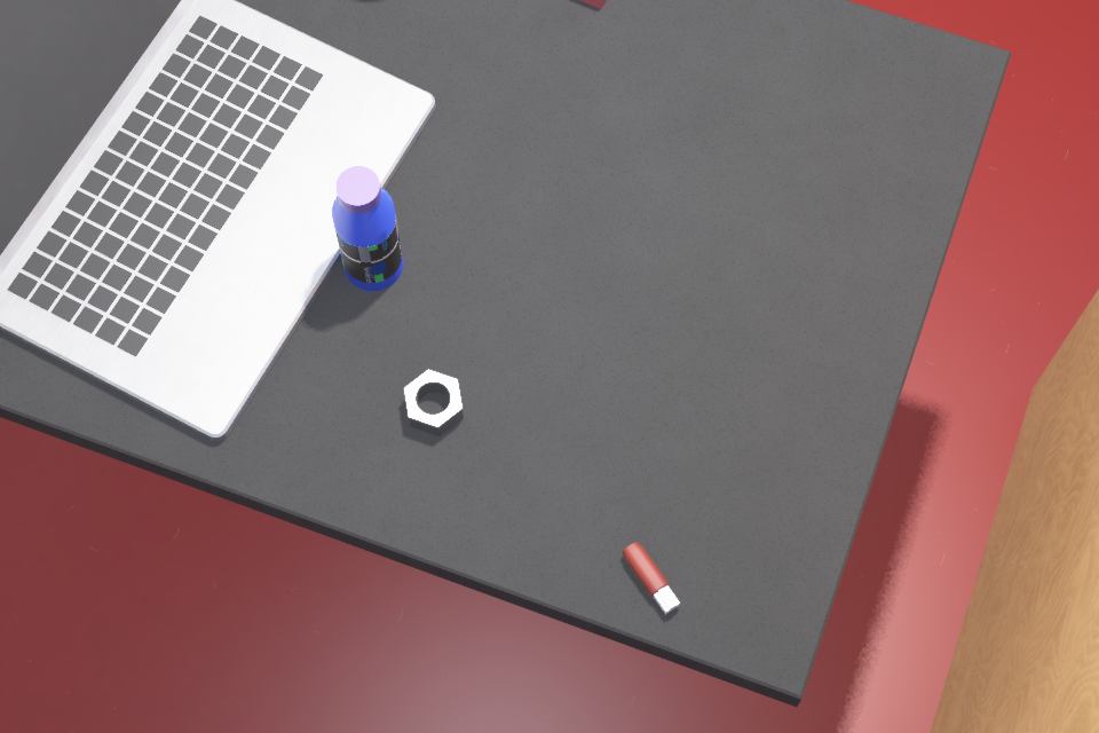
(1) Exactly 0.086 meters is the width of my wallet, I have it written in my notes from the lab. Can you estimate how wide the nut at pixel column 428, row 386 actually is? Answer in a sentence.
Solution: The width across the nut at pixel column 428, row 386 works out to 0.04 meters.
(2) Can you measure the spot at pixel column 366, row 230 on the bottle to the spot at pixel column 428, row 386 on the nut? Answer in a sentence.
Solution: Measured in 3D, the distance from the spot at pixel column 366, row 230 on the bottle to the spot at pixel column 428, row 386 on the nut is 0.12 meters.
